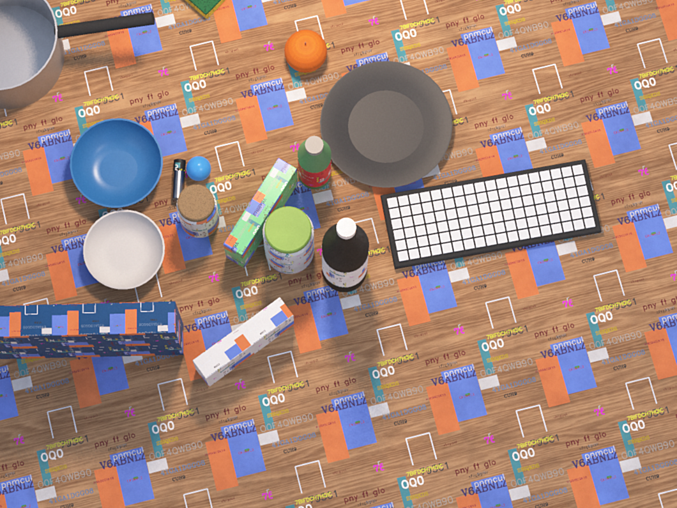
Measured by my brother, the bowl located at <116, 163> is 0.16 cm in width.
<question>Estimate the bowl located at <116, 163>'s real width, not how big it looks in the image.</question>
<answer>I think there's been a mix-up: it looks like 0.16 m, not 0.16 cm.</answer>
